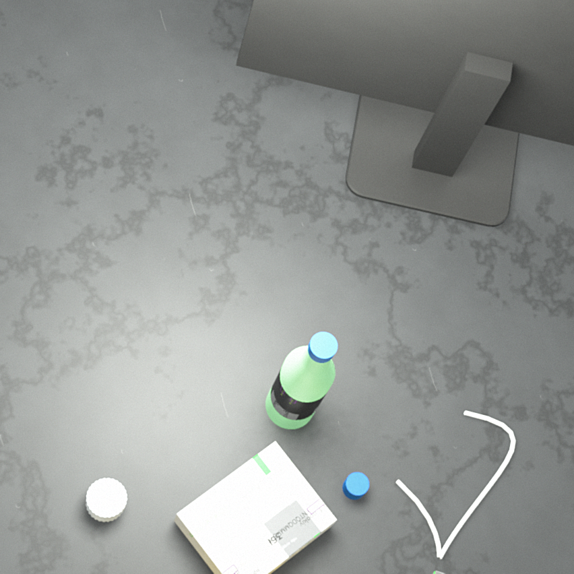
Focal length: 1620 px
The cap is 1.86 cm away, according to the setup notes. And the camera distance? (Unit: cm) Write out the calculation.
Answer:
1.86 cm can't be right, so I'll go by the picture.
Physical size: about 4.4 cm
Edge pixels: (87, 496), (125, 504)
Size in the image = sqrt((125 - 87)^2 + (504 - 496)^2) = 39 px
Distance from the camera = focal length * physical size / size in the image = 1620 * 4.4 / 39 = 182.8 cm
